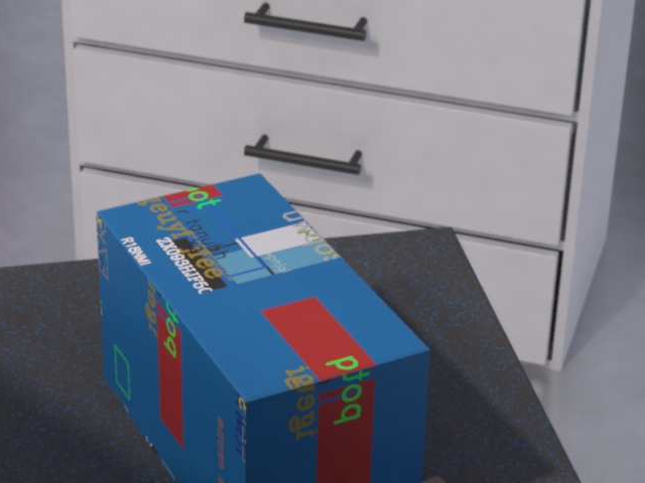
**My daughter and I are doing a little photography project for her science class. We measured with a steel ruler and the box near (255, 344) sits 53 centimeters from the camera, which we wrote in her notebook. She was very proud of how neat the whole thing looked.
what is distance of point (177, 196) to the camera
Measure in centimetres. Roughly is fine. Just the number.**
60

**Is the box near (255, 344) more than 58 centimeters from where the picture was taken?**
nope

